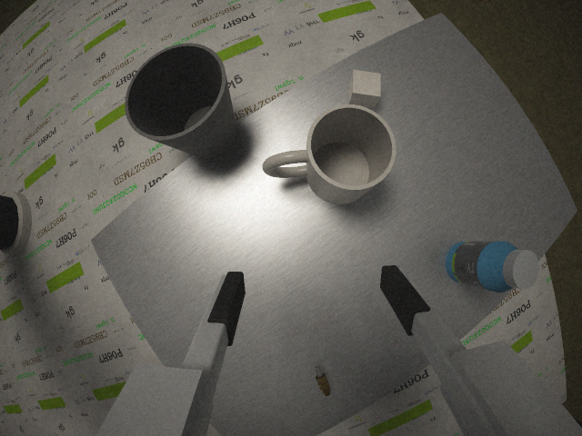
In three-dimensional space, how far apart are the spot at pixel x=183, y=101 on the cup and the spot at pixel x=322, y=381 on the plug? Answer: 313 mm
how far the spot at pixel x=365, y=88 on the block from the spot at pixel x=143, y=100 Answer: 206 mm
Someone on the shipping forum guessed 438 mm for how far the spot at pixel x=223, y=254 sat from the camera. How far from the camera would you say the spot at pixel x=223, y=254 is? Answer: 286 mm
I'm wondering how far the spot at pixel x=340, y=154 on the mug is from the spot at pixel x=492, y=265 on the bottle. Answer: 174 mm
